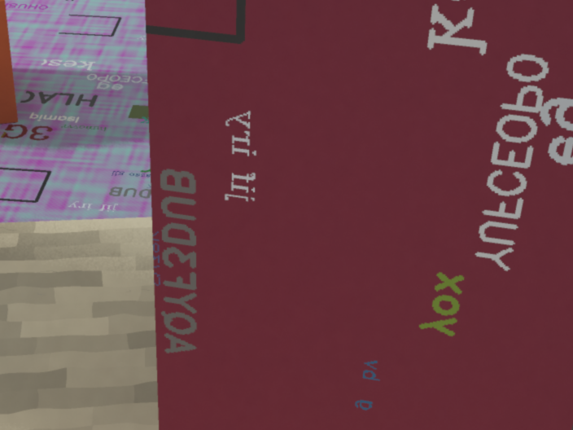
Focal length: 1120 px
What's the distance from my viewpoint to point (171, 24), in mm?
206 mm.
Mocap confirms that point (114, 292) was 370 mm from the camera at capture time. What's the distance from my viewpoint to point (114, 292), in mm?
370 mm.
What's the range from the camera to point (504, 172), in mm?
209 mm.
